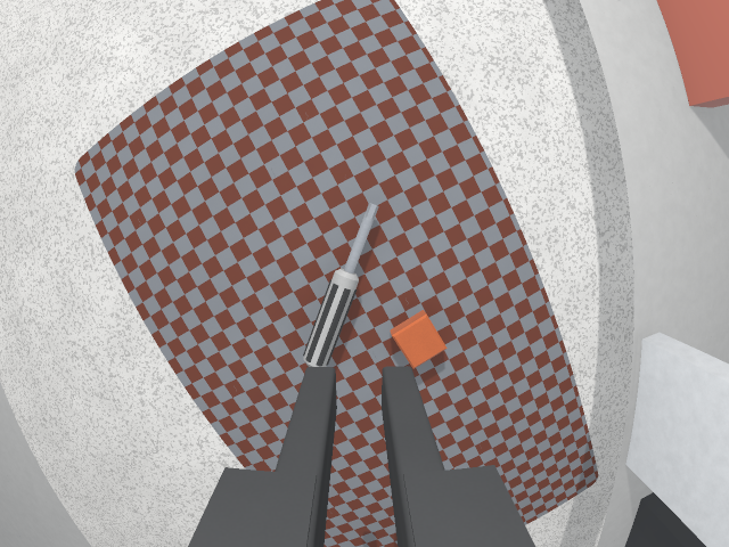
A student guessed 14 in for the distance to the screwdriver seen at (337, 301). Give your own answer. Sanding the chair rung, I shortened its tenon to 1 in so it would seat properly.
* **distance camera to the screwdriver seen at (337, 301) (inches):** 10
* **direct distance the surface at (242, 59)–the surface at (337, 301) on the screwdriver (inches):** 8
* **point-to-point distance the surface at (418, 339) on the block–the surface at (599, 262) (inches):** 7
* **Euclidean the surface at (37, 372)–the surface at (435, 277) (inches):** 16
